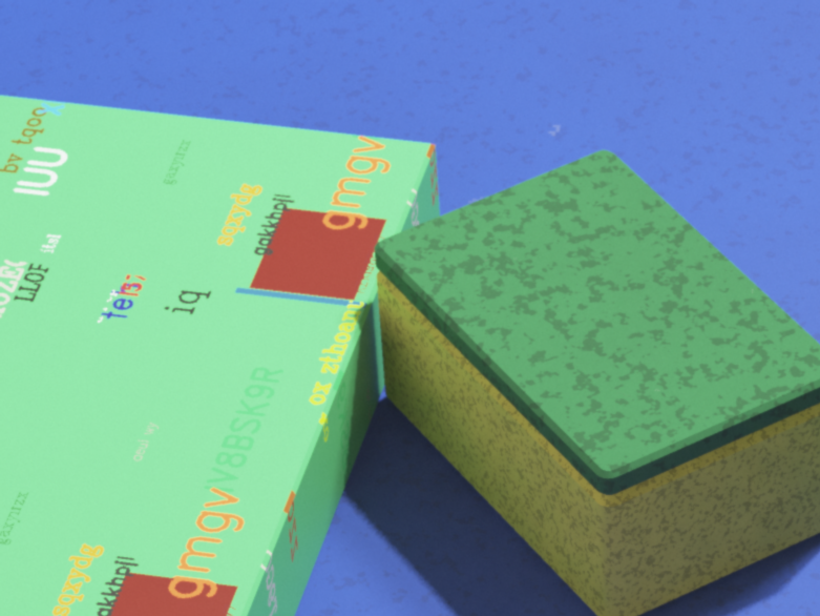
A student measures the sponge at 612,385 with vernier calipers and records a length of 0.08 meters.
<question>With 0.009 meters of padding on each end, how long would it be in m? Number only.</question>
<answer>0.098</answer>
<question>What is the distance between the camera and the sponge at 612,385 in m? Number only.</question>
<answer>0.804</answer>
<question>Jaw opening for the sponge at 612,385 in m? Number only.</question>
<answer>0.056</answer>
